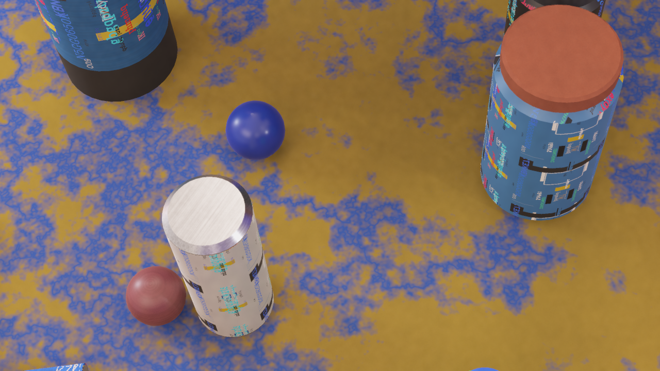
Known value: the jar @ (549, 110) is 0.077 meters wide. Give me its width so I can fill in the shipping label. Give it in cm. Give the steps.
Real size = 7.7 cm (given)
No estimate is needed, so the answer is 7.7 cm.
